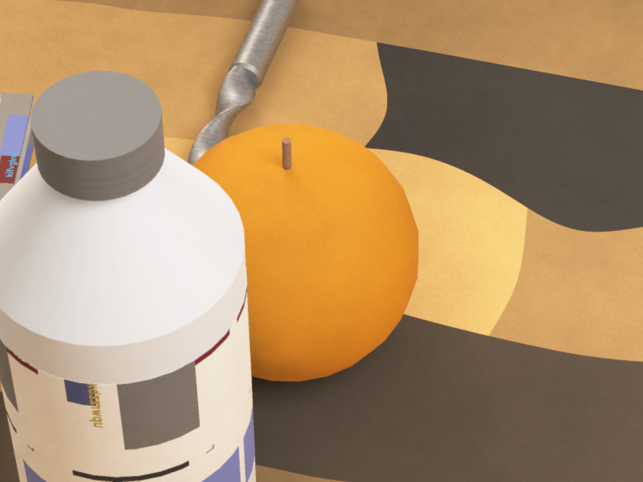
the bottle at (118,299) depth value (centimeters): 46.1
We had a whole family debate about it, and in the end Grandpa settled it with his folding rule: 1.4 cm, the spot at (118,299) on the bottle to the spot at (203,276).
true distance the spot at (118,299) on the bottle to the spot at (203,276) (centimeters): 1.4
